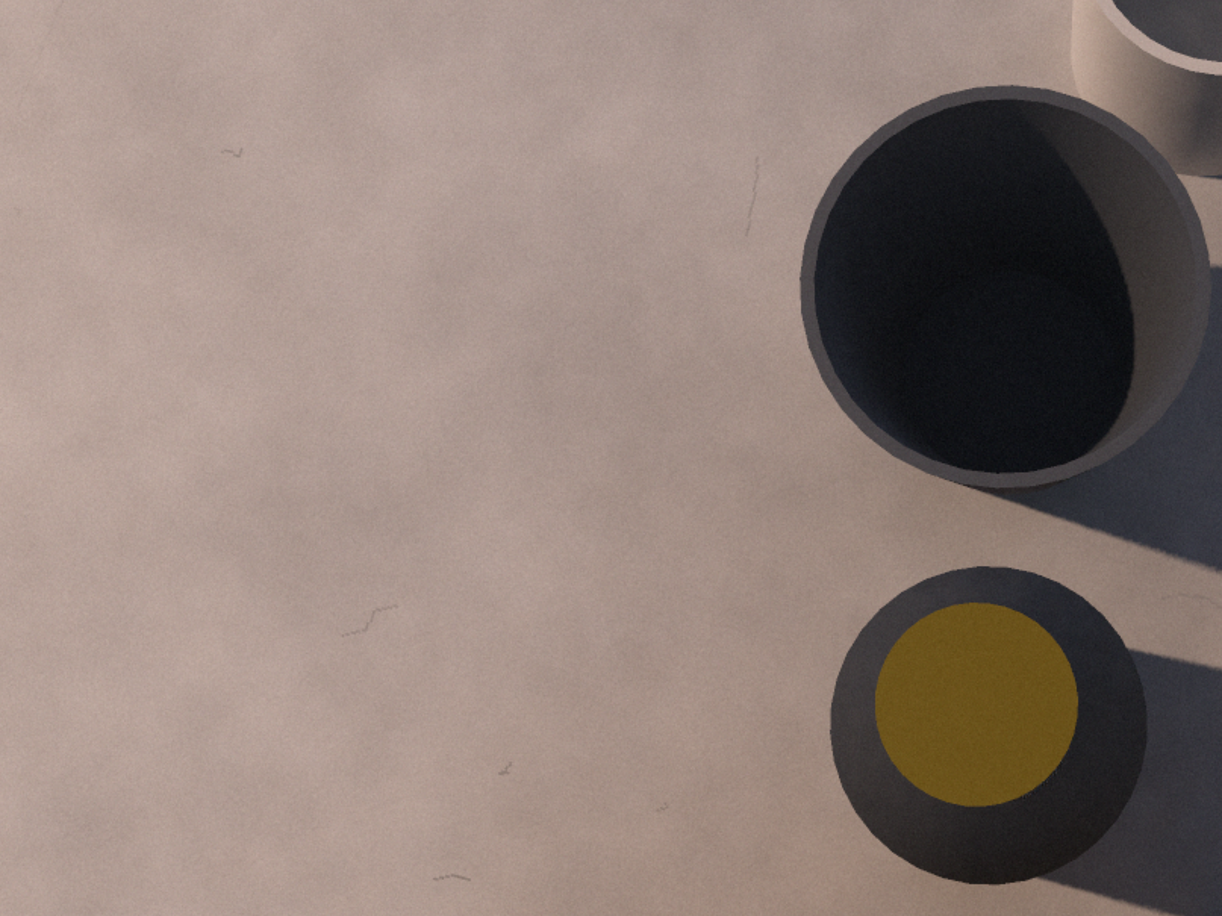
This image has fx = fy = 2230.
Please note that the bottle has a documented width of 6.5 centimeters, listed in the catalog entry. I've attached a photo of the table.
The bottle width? 6.5 centimeters
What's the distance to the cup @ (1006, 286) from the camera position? 63 centimeters
